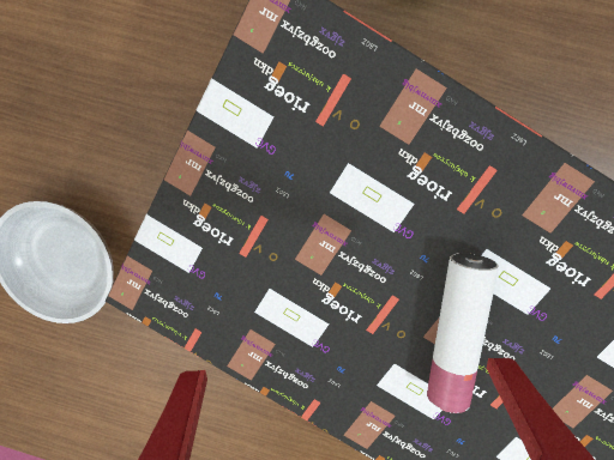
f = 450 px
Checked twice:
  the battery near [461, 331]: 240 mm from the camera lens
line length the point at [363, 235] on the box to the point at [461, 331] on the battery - 73 mm
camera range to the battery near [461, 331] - 240 mm
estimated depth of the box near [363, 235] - 257 mm
